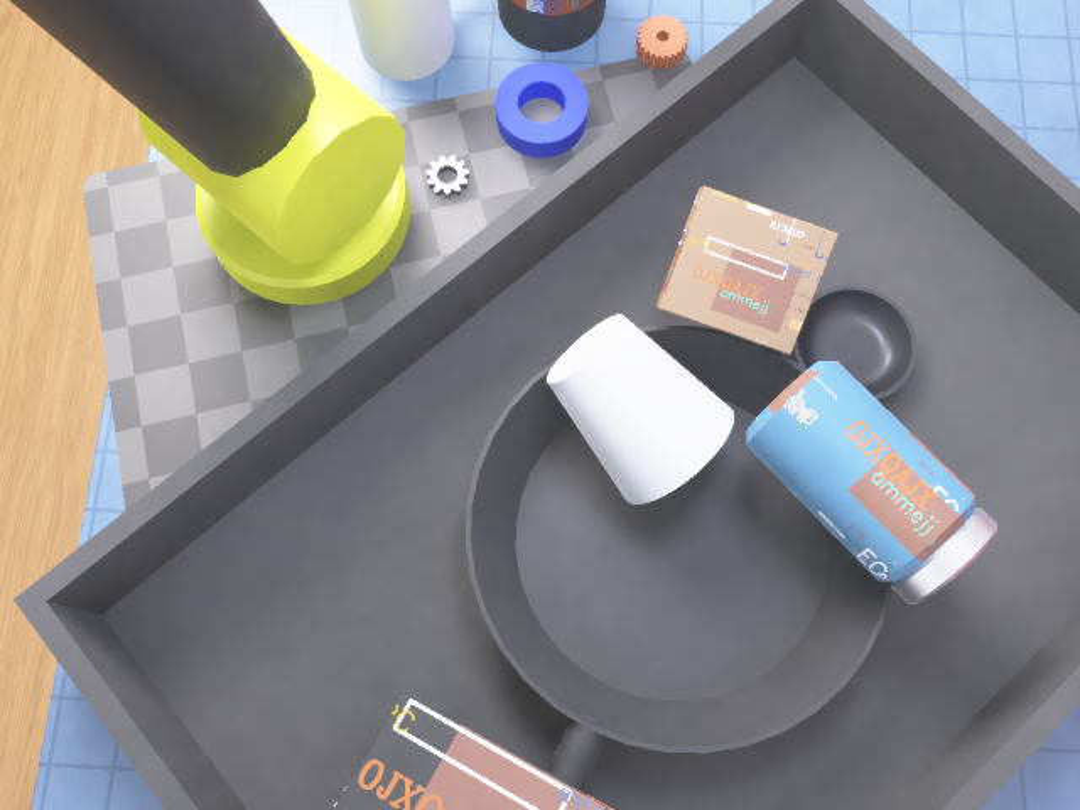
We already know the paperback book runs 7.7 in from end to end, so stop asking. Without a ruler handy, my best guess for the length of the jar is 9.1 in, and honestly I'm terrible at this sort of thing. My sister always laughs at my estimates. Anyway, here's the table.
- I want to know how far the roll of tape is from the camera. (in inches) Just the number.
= 27.5
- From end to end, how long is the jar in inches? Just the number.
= 4.8
